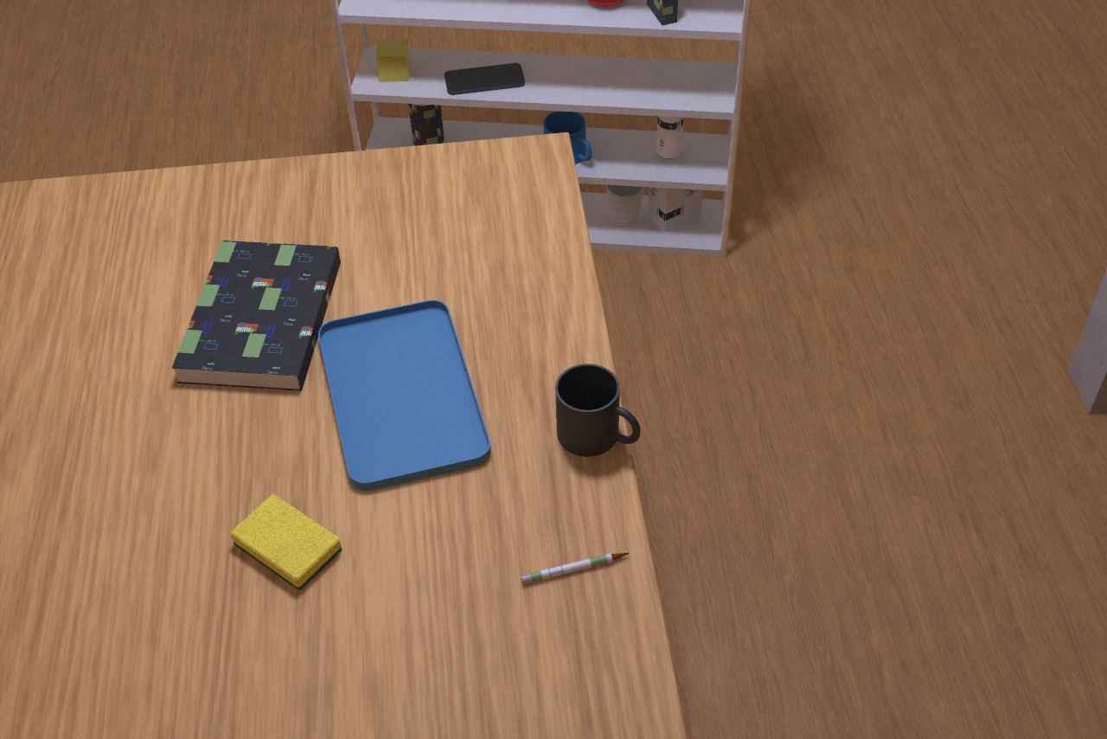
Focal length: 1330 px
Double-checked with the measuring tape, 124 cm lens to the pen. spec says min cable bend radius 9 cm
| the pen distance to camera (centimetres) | 124 |
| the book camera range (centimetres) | 145 |
